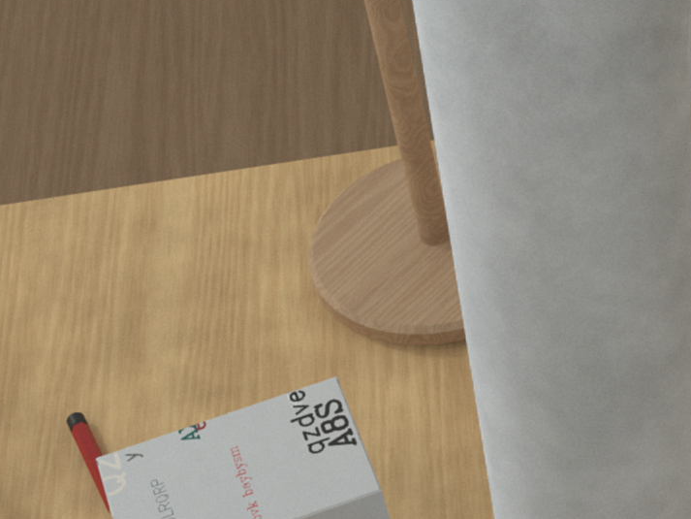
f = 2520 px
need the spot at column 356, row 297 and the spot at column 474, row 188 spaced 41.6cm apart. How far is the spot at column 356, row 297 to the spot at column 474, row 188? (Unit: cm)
The distance is about 54.6cm.

